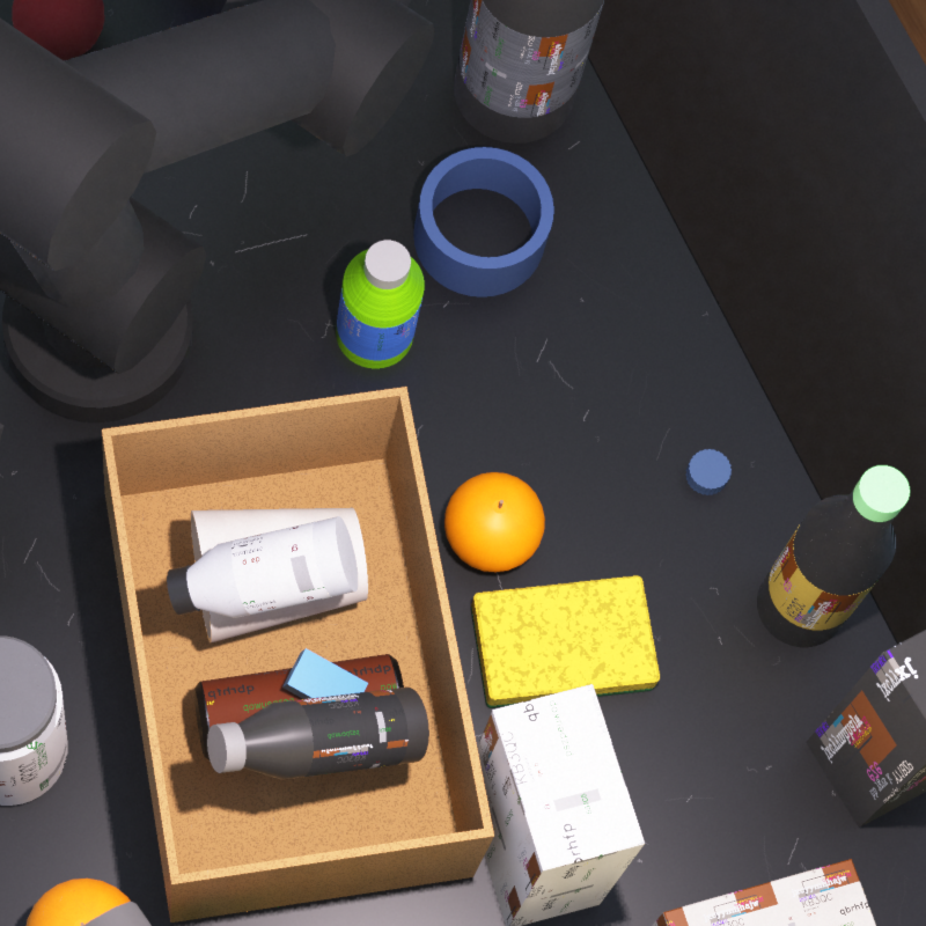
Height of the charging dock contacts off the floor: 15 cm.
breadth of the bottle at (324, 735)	5 cm
